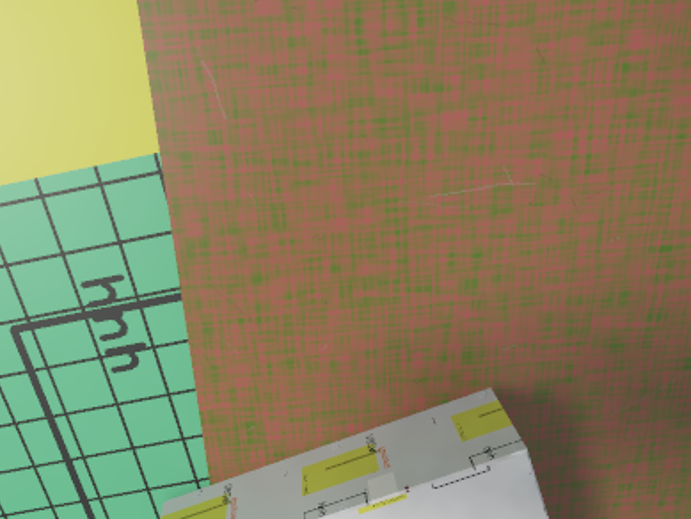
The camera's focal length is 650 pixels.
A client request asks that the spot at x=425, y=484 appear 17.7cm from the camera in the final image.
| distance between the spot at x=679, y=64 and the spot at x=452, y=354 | 11.6cm |
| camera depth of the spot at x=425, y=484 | 20.4cm |
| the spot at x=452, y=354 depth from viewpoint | 23.6cm |
